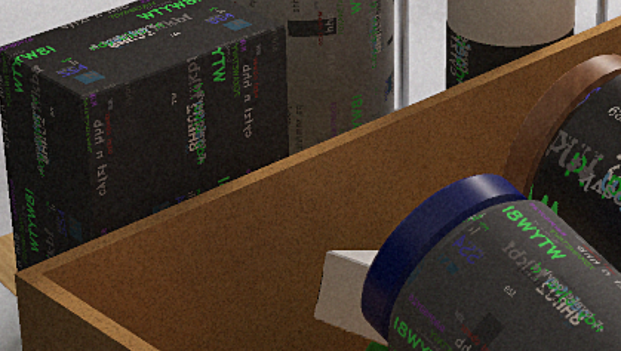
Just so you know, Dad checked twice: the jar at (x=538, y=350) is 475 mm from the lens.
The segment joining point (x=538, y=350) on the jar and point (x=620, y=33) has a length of 247 mm.
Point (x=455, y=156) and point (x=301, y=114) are 88 mm apart.
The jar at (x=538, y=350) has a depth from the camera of 475 mm.
